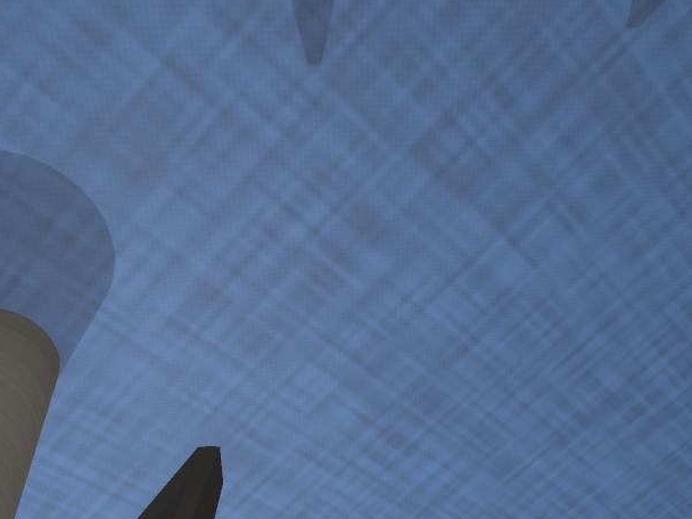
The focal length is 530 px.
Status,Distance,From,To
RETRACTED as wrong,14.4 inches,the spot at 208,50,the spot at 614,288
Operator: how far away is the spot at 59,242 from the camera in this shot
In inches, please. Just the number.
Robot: 7.4
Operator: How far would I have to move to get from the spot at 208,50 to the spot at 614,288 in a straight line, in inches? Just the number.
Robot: 7.7
